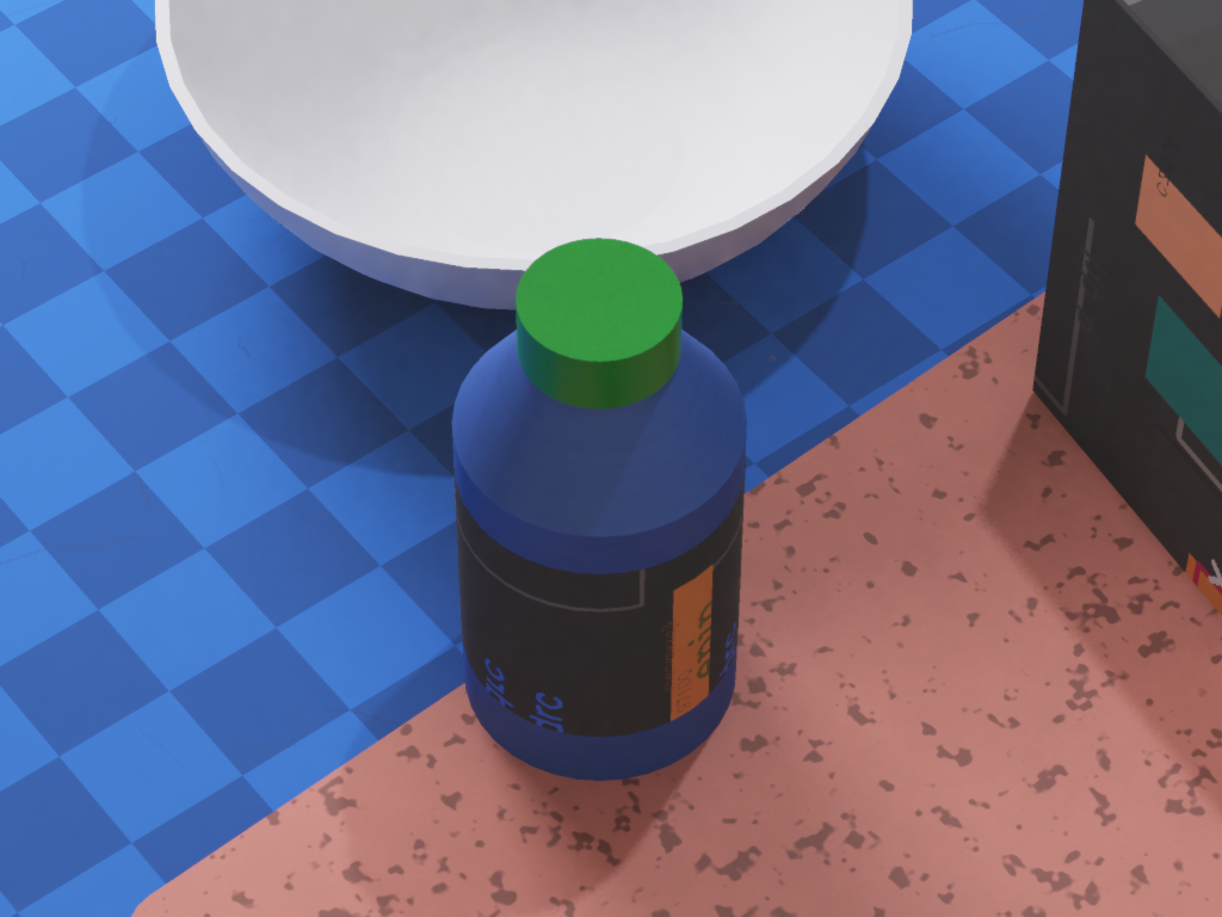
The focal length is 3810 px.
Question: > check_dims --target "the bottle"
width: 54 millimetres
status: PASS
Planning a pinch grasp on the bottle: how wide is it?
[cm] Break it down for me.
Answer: Actual size ≈ 5.4 cm (from the question)
Answer: 5.4 cm
